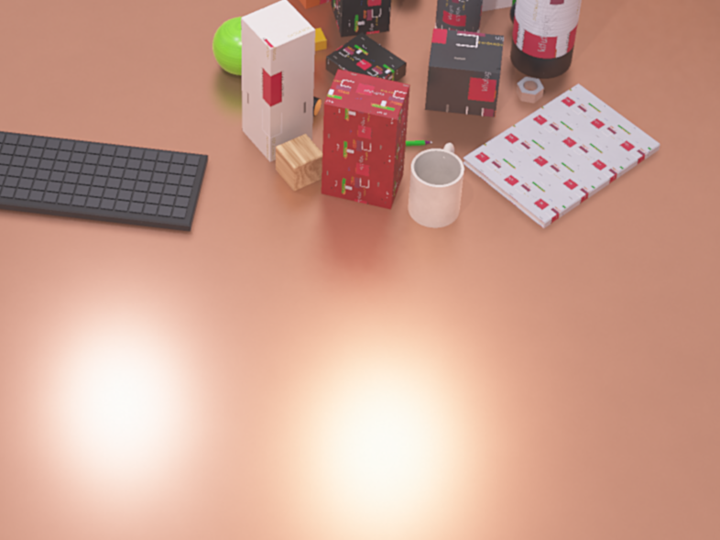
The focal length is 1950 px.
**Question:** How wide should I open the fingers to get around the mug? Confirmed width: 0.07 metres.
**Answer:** 0.07 metres.

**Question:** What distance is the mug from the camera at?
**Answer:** About 2.71 metres.

